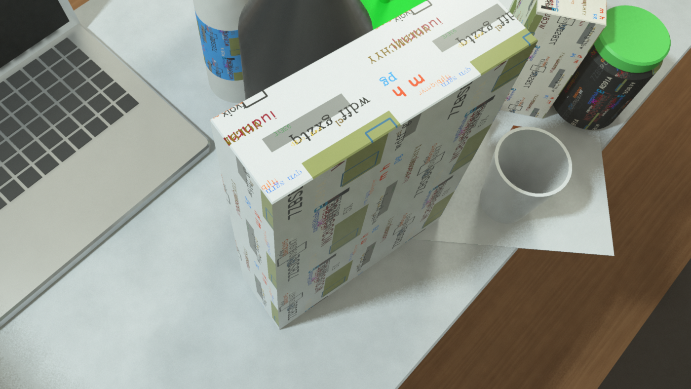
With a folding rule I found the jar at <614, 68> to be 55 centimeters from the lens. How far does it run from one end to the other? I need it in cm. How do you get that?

Distance ≈ 55.0 cm (as stated)
Endpoints: (582, 128), (649, 12)
Size in pixels = √((649 - 582)² + (128 - 12)²) = 134 px
Focal length ≈ 650 px
Physical size = distance · size in pixels / focal length = 55.0 · 134 / 650 = 11.3 cm
